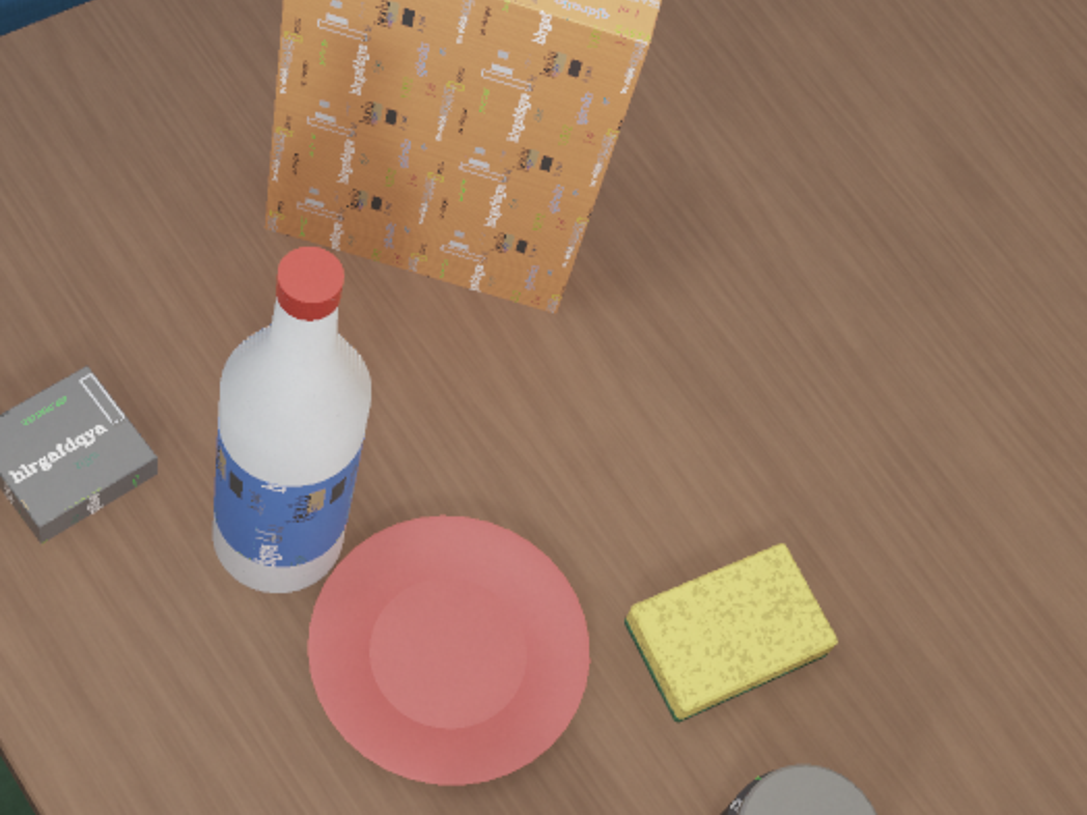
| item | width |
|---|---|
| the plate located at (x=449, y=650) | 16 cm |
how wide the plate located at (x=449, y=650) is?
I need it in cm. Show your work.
Physical size ≈ 16.0 cm (given)
There's nothing to calculate: the width is 16.0 cm.
